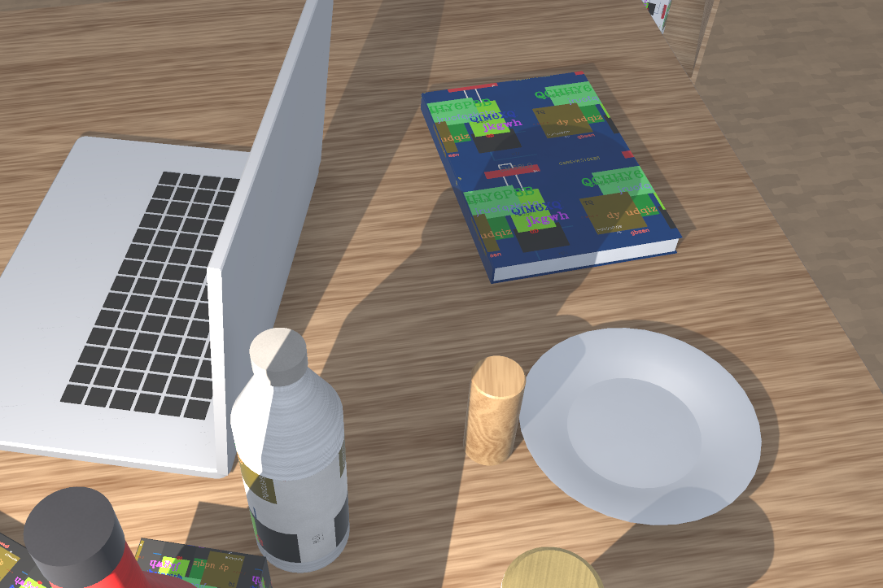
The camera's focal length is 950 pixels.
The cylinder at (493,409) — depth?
Roughly 0.629 meters

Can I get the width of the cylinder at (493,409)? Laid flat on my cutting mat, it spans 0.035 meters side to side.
0.035 meters

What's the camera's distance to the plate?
Roughly 0.703 meters

